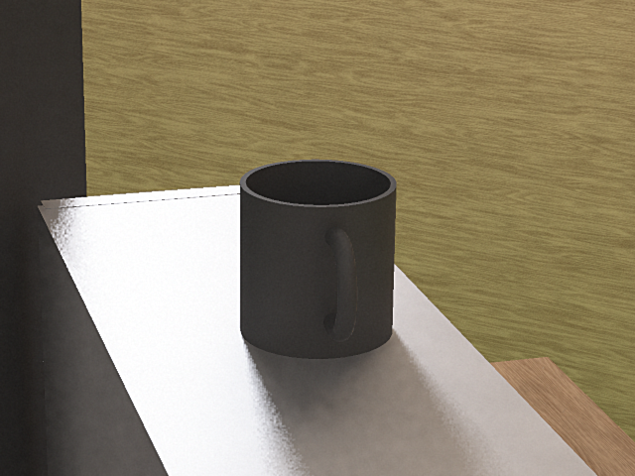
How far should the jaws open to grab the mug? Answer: 0.079 meters
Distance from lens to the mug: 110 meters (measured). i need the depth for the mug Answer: About 0.949 meters, going by the photo. Is 110 meters a typo?
